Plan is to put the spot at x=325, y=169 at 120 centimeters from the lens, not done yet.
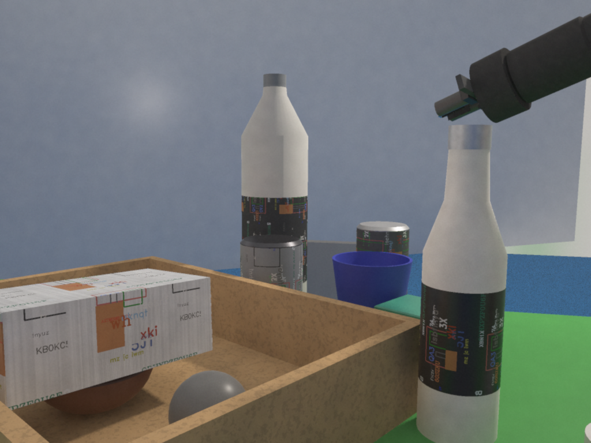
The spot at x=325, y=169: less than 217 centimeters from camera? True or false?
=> false
